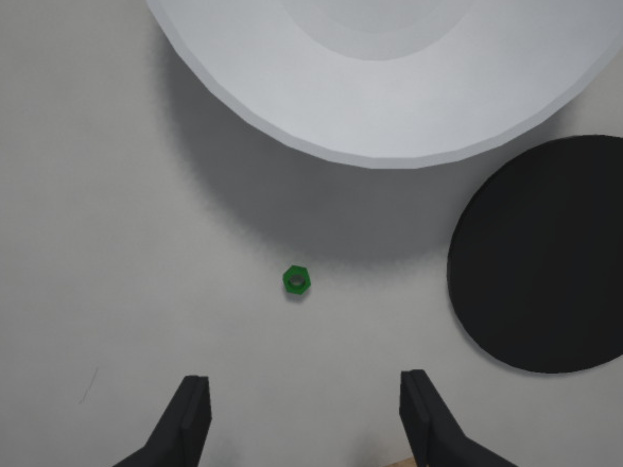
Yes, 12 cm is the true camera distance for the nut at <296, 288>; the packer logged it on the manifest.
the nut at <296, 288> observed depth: 12 cm.
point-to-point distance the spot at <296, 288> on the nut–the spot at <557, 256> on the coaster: 7.4 cm.
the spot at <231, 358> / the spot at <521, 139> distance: 10.3 cm.
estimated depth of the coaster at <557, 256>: 11.9 cm.
